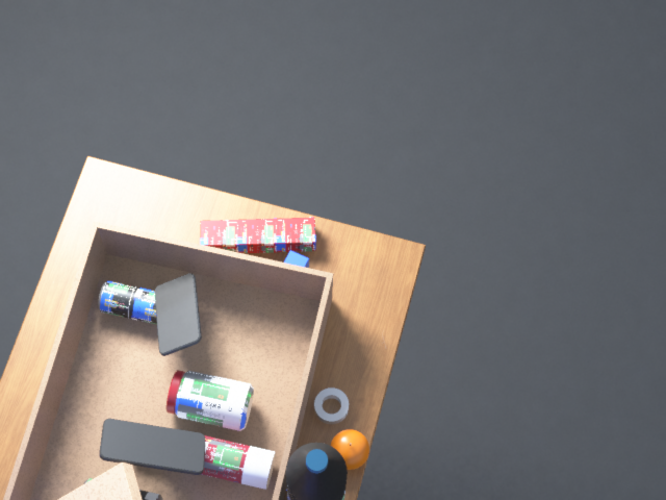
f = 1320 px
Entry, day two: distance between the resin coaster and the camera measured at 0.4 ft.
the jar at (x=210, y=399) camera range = 6.8 ft.
